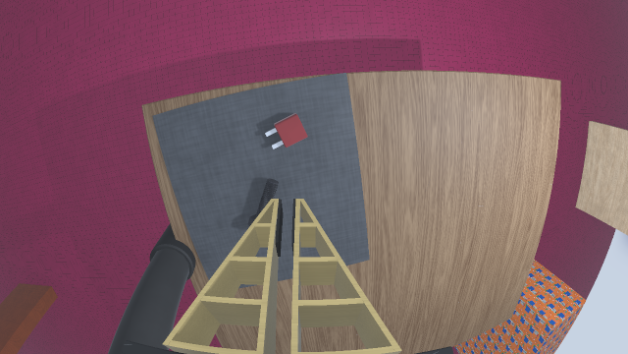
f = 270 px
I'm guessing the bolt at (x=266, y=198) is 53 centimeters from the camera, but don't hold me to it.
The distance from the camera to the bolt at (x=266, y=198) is 43.3 centimeters.
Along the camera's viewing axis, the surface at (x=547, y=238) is 173.6 centimeters out.
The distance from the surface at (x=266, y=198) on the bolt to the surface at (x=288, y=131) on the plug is 11.2 centimeters.
